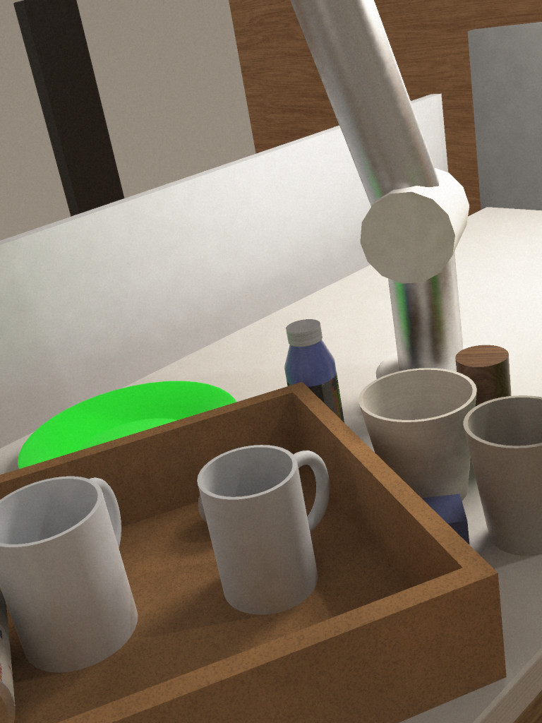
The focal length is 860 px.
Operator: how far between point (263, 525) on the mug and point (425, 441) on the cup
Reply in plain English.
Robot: In the real scene, point (263, 525) on the mug and point (425, 441) on the cup are separated by 14.4 cm, point to point.
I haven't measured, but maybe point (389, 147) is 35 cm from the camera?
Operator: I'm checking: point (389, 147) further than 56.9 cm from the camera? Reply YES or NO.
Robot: YES.
